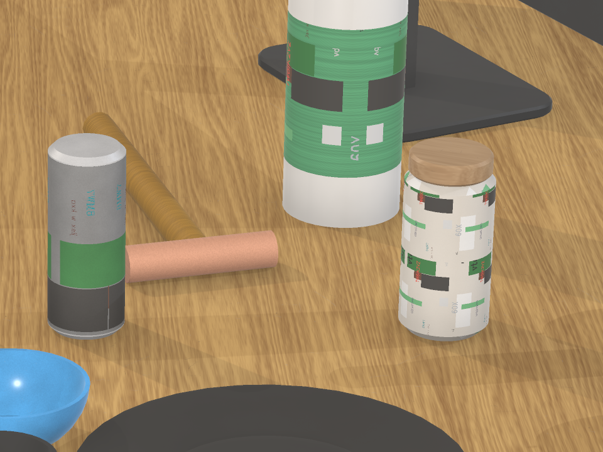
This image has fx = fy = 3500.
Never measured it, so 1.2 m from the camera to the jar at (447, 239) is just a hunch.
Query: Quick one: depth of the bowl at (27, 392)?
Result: Estimated at 2.28 m.
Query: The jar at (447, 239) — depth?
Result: 2.37 m.
